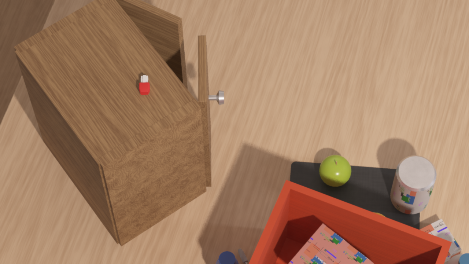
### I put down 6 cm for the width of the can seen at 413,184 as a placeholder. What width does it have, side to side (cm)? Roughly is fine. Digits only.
7

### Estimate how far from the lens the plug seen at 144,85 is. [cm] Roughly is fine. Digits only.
204

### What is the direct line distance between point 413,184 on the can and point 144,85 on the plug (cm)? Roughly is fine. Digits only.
54

